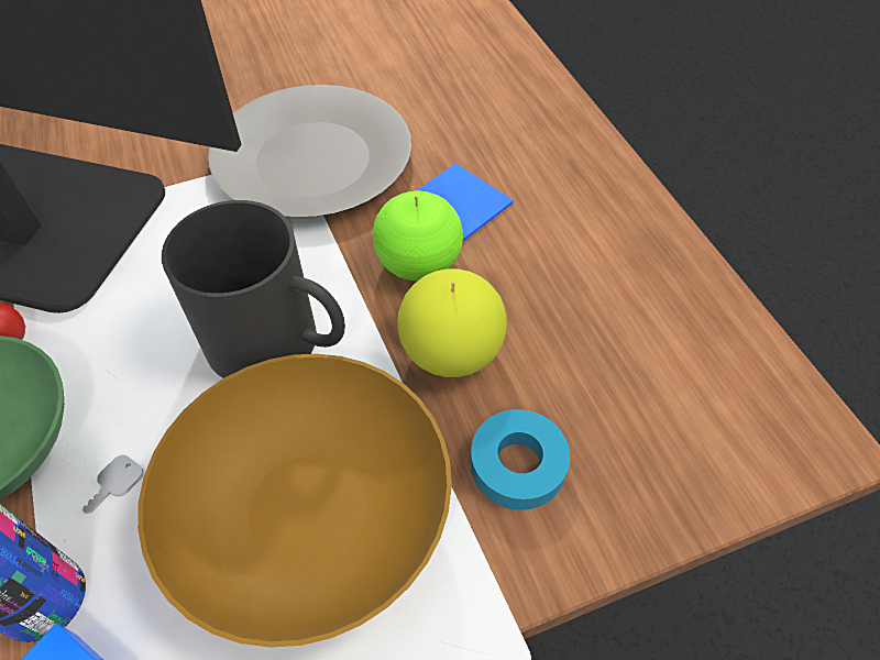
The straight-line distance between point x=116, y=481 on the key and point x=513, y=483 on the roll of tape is 11in.
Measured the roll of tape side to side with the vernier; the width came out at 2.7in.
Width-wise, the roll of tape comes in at 2.7in.
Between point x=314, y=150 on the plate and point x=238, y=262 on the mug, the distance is 7.9in.
